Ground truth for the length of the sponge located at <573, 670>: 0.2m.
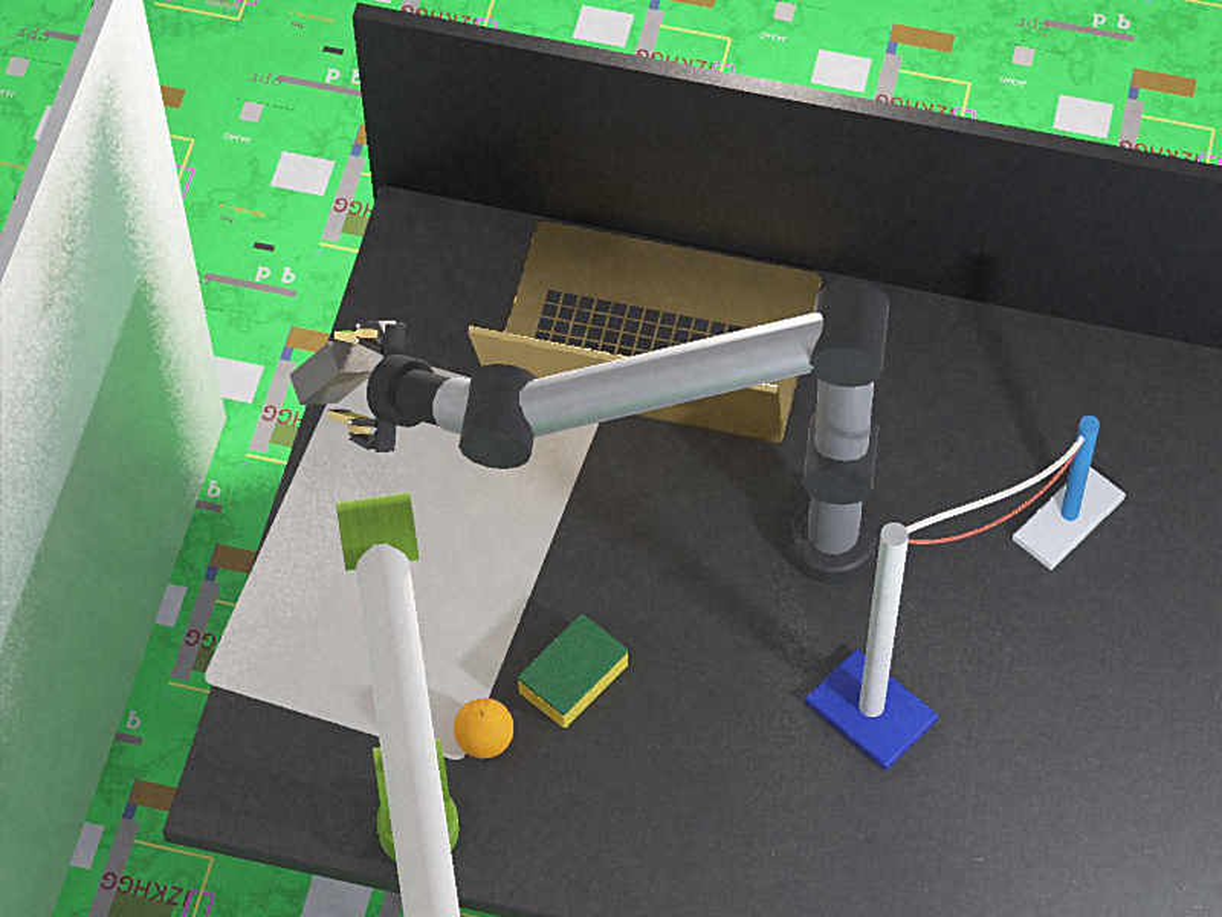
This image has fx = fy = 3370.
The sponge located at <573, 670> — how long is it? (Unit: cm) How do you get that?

Physical span = 20.0 cm (as stated)
There's nothing to calculate: the length is 20.0 cm.
